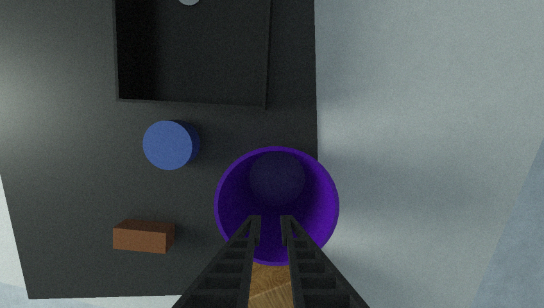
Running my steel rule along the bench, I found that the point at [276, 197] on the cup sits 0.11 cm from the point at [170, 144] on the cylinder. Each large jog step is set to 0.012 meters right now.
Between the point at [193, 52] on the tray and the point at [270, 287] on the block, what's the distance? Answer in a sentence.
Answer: My estimate is 0.221 meters.
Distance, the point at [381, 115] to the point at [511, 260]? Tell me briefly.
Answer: 1.098 meters
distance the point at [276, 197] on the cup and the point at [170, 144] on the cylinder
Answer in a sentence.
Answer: It looks closer to 0.113 meters, so I'd double-check that 0.11 cm.
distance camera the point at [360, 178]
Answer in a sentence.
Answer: The depth is 0.265 meters.
